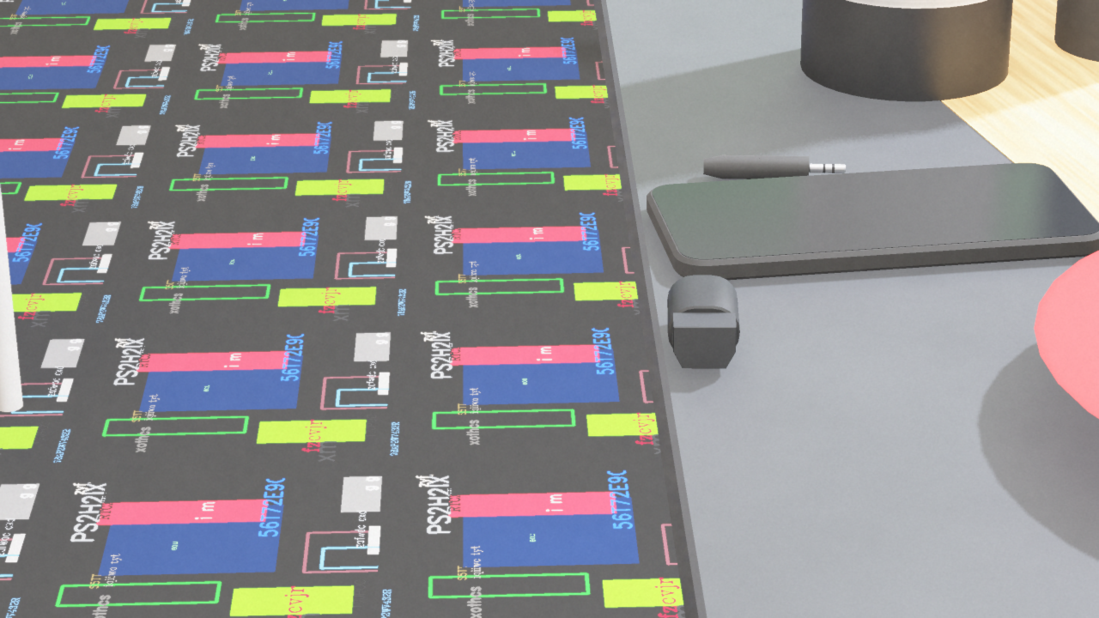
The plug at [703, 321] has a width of 2.3 cm.
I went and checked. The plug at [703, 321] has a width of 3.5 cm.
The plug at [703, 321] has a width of 3.5 cm.
